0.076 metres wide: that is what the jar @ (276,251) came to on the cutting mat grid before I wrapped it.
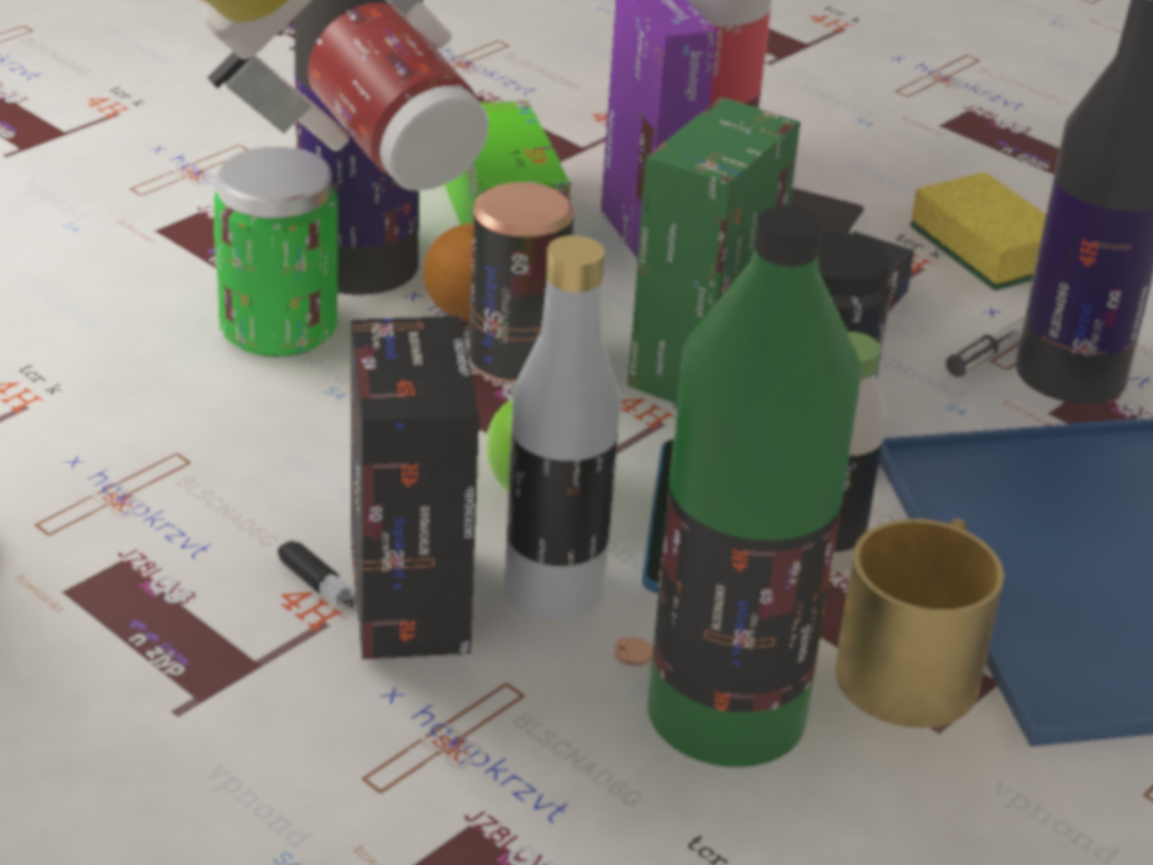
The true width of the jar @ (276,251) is 0.076 metres.
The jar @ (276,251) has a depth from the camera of 1.341 metres.
